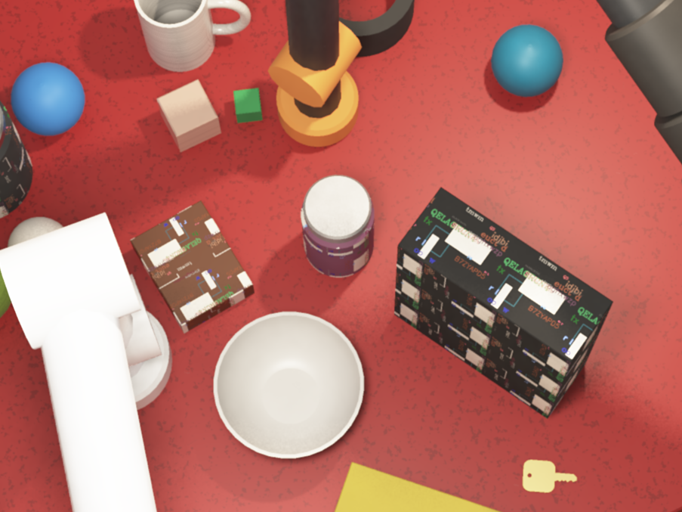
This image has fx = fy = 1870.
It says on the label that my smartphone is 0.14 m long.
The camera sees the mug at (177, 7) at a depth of 1.77 m.
